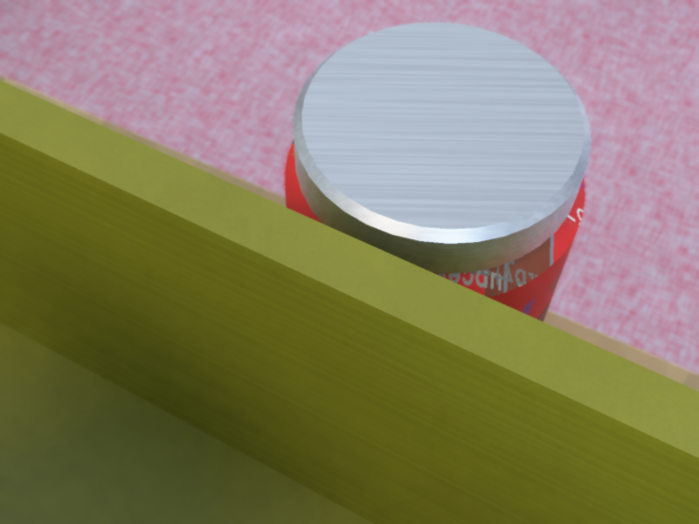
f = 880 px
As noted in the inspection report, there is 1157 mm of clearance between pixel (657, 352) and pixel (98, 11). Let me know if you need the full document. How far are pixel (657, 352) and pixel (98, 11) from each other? 1157 mm
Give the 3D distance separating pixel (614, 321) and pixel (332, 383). roughly 1156 mm
